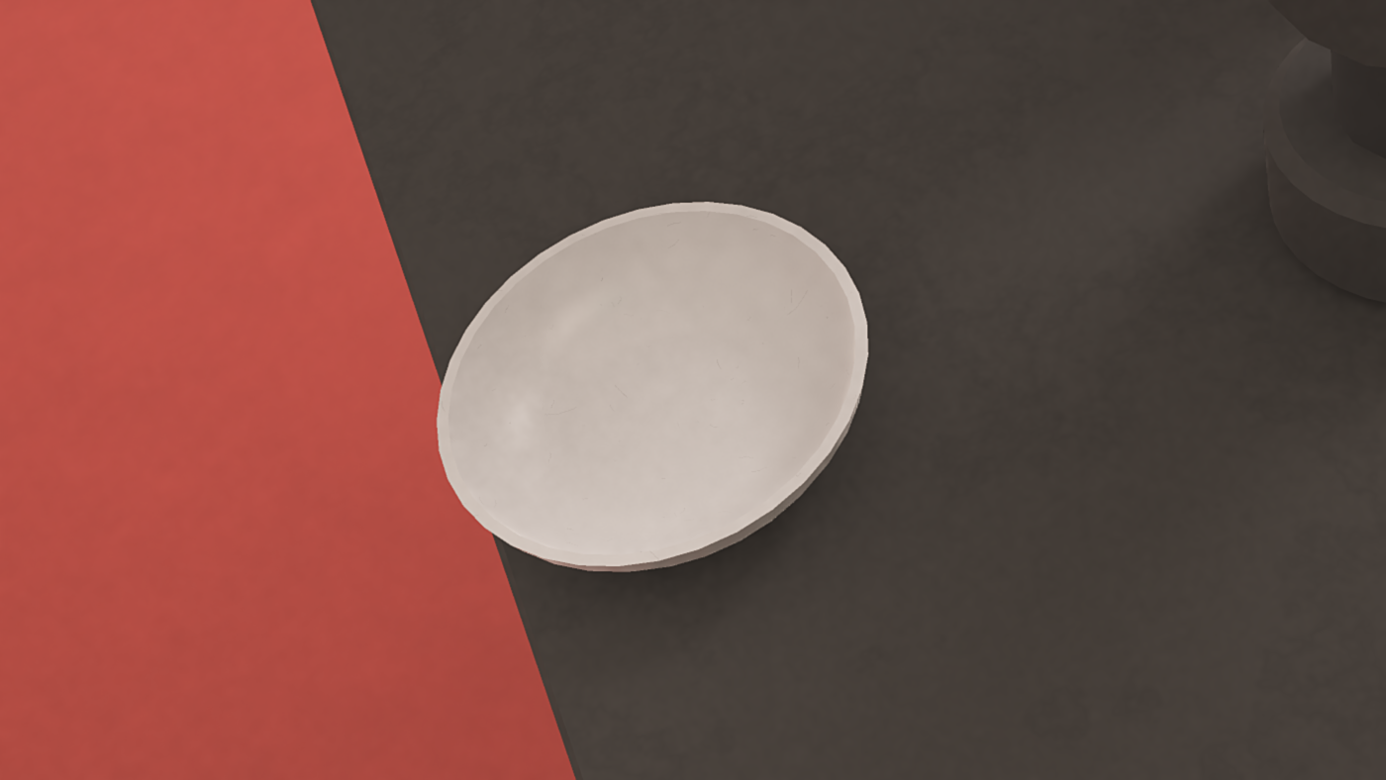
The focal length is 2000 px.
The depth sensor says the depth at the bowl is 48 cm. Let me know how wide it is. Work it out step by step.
Depth = 48.0 cm (given)
Opposite edges: (450, 481), (858, 295)
Apparent size = sqrt((858 - 450)**2 + (481 - 295)**2) = 448 px
Real size = depth * apparent size / focal length = 48.0 * 448 / 2000 = 10.8 cm
